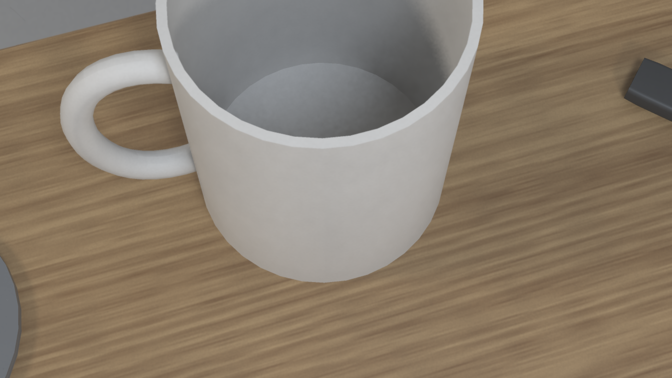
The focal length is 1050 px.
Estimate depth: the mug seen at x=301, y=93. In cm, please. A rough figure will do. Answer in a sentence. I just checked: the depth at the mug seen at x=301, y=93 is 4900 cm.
About 40 cm, going by the photo. Is 4900 cm a typo?
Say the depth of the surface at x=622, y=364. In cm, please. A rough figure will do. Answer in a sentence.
I'd say 36 cm.
